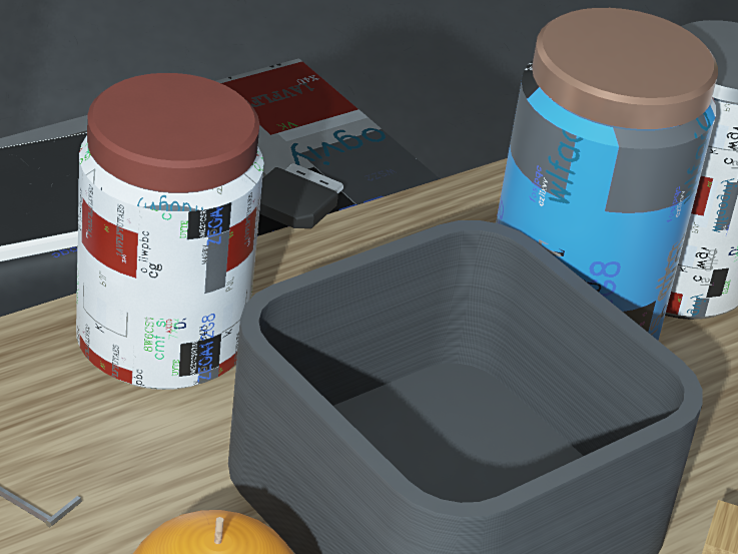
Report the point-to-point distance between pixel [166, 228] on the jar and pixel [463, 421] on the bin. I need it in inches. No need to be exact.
6 inches.

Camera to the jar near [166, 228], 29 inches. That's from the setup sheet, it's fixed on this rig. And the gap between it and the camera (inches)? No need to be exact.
29 inches.

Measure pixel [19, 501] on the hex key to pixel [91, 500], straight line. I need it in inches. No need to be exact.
1 inch.

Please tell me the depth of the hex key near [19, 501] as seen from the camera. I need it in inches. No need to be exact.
29 inches.

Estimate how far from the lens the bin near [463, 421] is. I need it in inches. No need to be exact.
31 inches.

